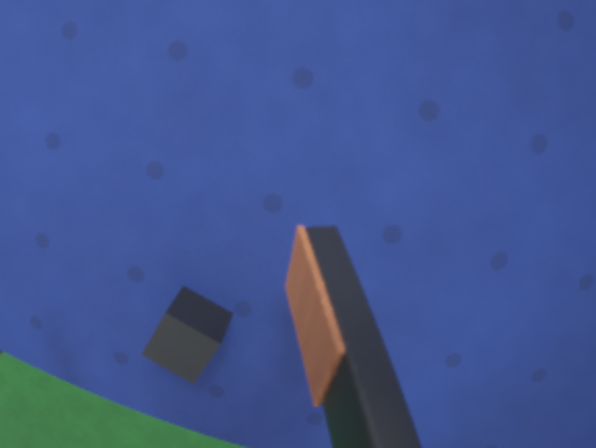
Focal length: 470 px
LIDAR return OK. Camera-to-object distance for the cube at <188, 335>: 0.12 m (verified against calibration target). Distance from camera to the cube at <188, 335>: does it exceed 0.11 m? yes
